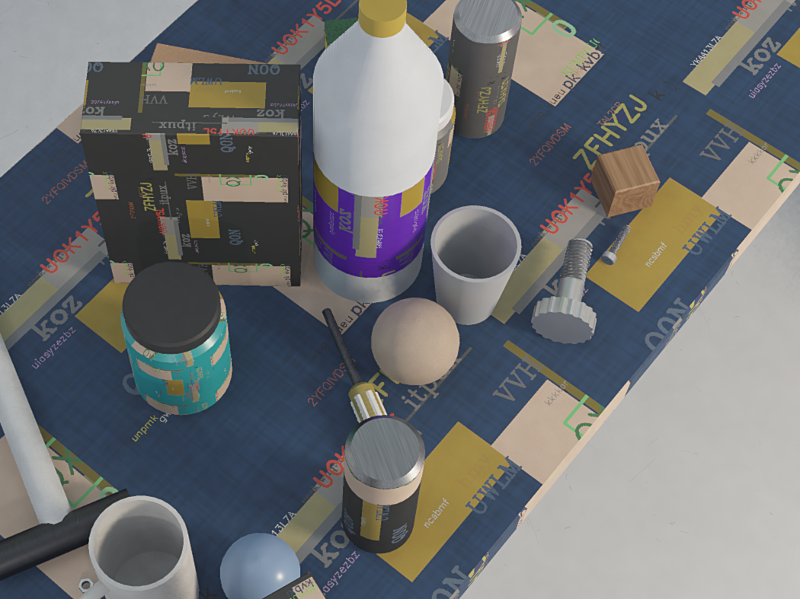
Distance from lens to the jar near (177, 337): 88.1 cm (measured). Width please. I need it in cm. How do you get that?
Distance from the camera ~ 88.1 cm (given)
Opposite edges: (127, 349), (227, 326)
Span in the image = sqrt((227 - 127)**2 + (349 - 326)**2) = 103 px
Focal length ~ 1500 px
Physical span = distance from the camera * span in the image / focal length = 88.1 * 103 / 1500 = 6.0 cm
